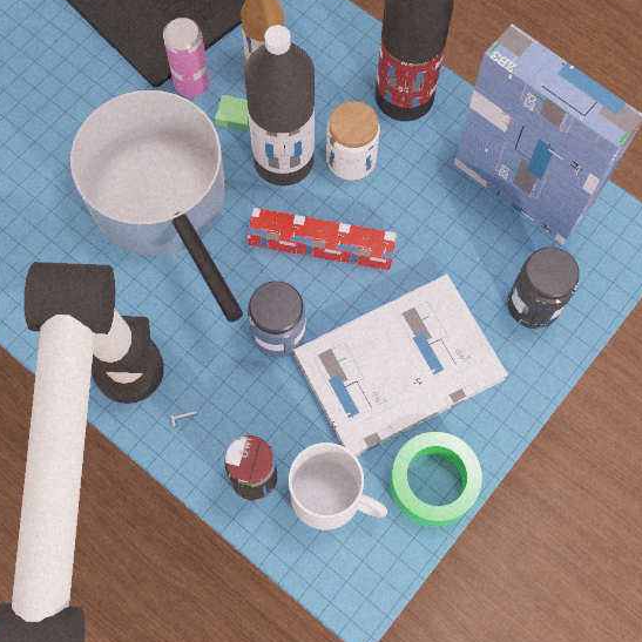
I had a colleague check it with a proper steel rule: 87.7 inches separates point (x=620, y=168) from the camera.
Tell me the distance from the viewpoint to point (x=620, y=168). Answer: The stated value is 87.7 inches.
